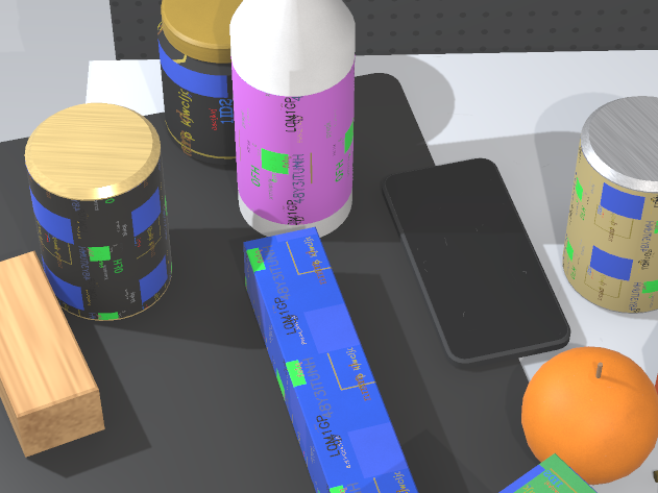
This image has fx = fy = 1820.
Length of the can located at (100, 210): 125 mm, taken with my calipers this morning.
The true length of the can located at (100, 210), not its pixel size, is 125 mm.
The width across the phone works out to 75 mm.
